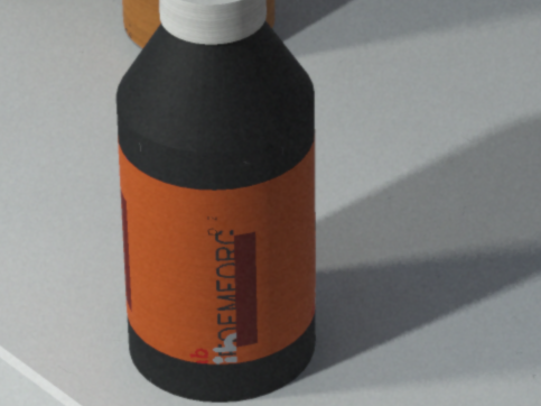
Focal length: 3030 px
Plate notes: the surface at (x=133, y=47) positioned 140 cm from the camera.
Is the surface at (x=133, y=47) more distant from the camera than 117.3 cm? yes
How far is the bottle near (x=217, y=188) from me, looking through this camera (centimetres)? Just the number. 113.4
